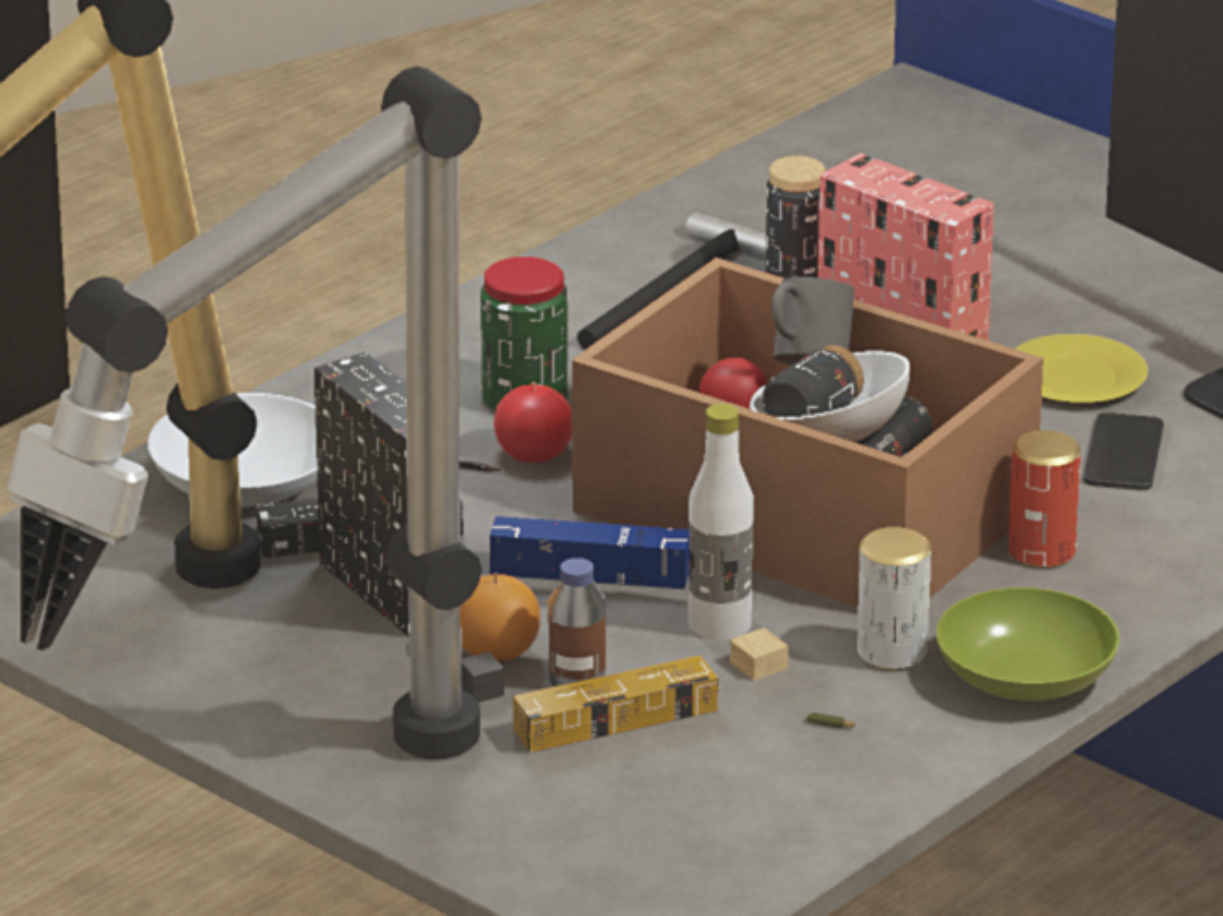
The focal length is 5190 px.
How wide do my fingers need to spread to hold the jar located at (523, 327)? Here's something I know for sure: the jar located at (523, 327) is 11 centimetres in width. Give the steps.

Real span ≈ 11.0 cm, as given
So the width is 11.0 cm.
